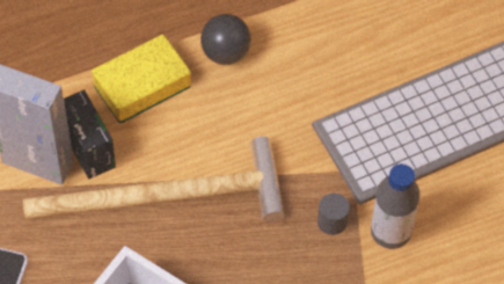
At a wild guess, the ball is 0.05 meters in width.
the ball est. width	0.06 meters
